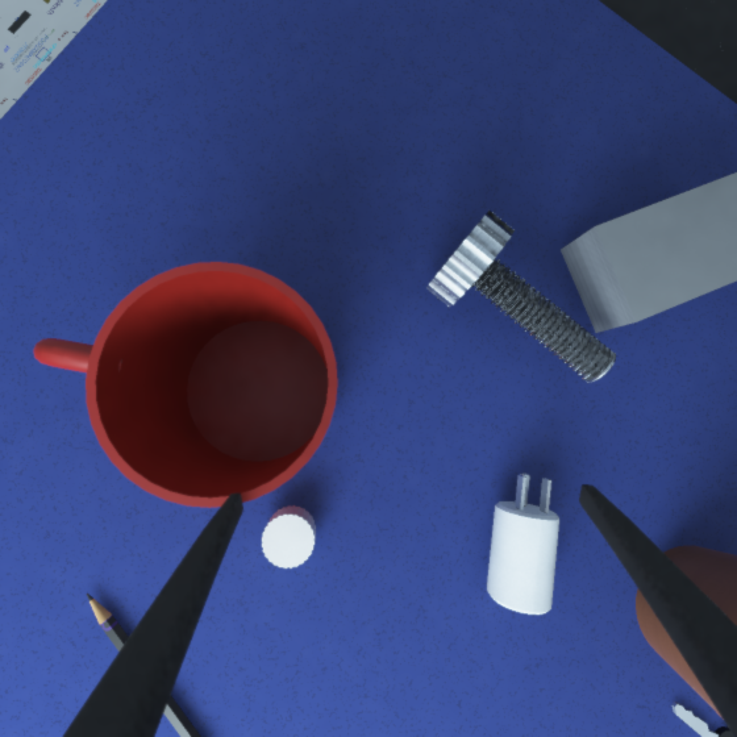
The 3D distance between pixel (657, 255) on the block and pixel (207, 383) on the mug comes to 9.3 in.
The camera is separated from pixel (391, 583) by 9.1 in.
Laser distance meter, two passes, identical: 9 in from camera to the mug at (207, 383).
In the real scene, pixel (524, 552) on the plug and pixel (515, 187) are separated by 7.7 in, point to point.
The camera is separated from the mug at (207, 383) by 9 in.
